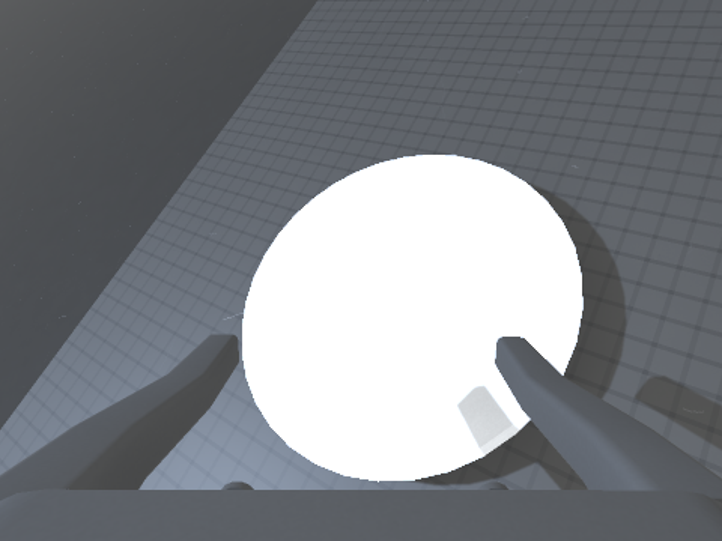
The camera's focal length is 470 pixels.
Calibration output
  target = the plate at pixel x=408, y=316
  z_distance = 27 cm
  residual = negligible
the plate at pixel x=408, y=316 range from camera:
27 cm
